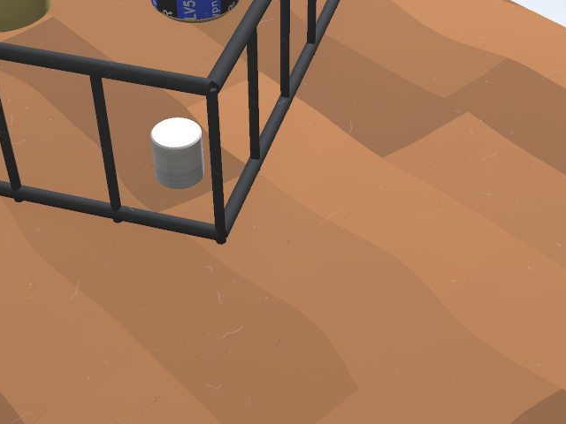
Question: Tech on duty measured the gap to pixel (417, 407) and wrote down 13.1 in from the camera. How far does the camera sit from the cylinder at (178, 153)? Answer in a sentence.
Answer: The cylinder at (178, 153) is at a depth of 15.7 in.

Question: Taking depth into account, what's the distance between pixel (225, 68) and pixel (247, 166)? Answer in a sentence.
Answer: From pixel (225, 68) to pixel (247, 166) it is 2.9 in.

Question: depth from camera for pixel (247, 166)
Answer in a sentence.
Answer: Pixel (247, 166) has a depth from the camera of 16.2 in.

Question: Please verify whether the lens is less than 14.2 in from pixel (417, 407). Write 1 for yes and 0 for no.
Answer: 1

